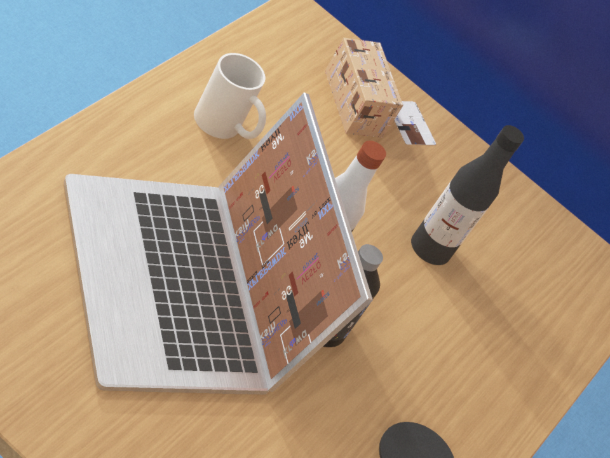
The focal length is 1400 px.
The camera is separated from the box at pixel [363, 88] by 1.96 meters.
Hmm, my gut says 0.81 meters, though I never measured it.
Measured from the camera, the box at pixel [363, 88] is 1.96 meters away.
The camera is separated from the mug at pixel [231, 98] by 1.83 meters.
